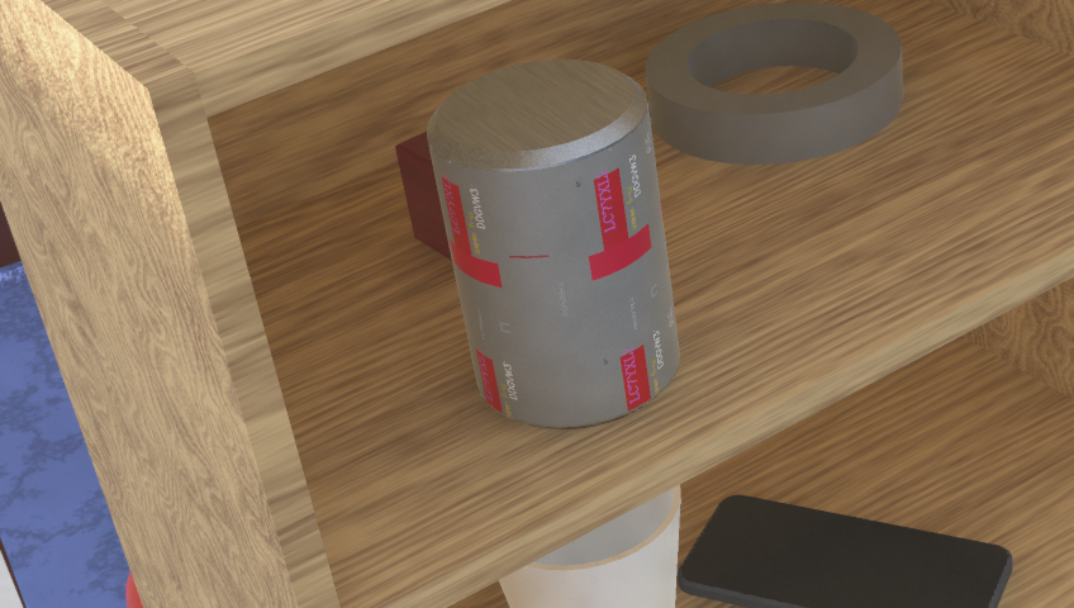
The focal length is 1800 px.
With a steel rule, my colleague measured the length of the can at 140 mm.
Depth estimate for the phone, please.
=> It's 908 mm away.
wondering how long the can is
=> It's 140 mm long.
